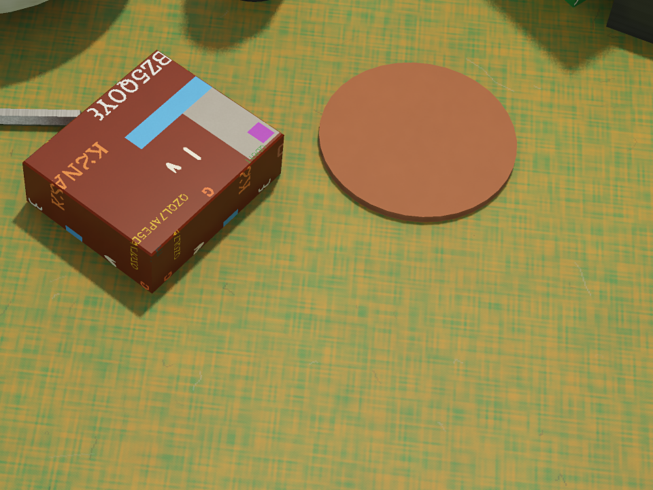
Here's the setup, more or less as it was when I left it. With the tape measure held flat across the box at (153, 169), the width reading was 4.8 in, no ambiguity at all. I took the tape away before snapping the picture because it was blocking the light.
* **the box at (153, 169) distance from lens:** 38.2 in.
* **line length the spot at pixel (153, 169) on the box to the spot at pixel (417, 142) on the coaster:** 6.7 in.
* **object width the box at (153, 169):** 4.8 in.
